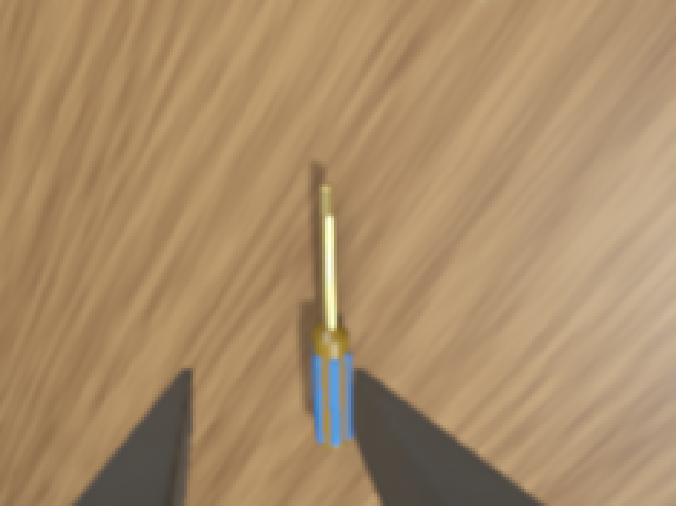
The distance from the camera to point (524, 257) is 263 mm.
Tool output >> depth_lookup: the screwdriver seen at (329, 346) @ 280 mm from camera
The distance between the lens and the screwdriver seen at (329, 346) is 280 mm.
